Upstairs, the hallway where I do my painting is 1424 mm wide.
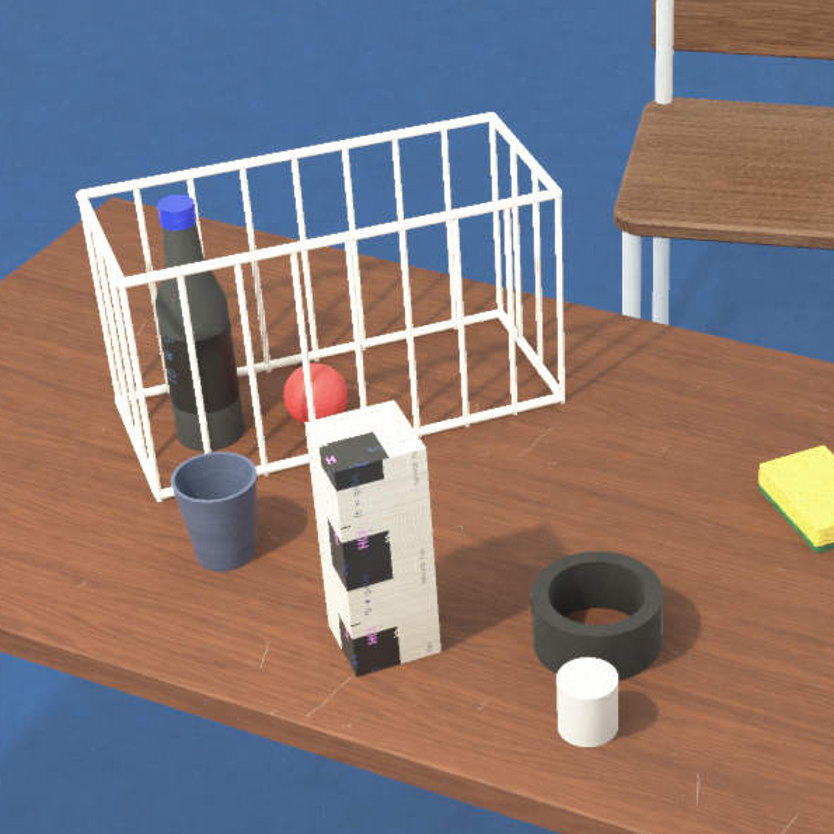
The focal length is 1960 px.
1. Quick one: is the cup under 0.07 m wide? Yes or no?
Yes
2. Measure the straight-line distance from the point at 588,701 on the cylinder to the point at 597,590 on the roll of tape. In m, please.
0.16
